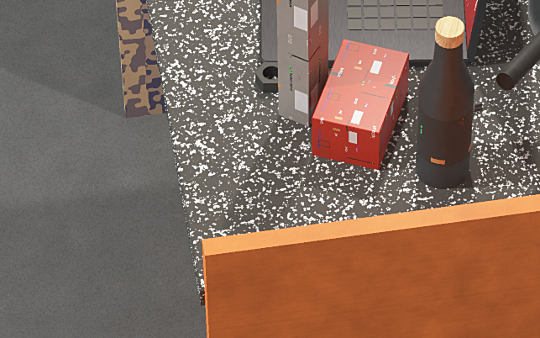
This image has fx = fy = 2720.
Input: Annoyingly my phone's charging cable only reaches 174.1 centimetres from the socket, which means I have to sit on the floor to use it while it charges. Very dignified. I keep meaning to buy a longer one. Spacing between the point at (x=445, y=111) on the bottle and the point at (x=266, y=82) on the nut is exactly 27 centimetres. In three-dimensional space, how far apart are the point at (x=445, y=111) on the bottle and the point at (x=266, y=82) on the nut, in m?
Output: 0.27m
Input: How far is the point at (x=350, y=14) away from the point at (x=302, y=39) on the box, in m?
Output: About 0.21m
